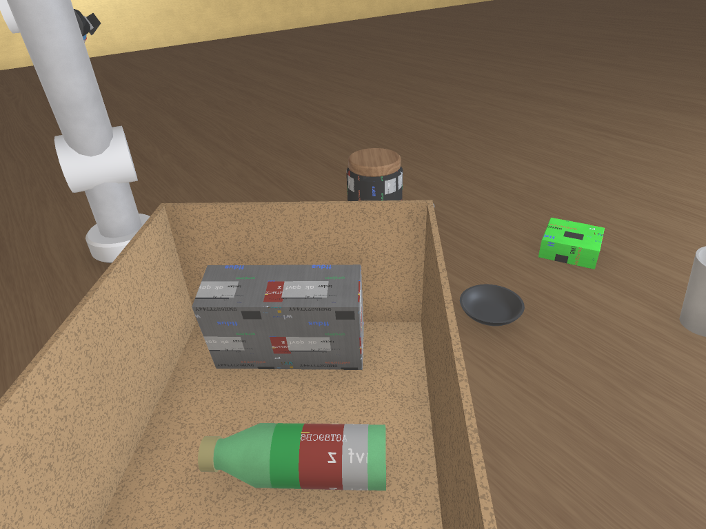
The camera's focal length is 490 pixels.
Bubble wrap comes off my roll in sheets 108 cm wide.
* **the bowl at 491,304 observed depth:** 64 cm.
